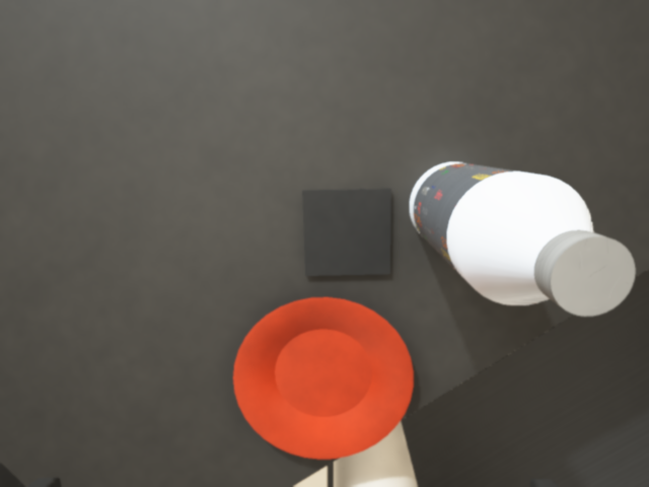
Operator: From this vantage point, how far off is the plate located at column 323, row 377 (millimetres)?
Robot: 359 mm
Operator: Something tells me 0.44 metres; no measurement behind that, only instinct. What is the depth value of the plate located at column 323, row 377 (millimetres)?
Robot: 359 mm
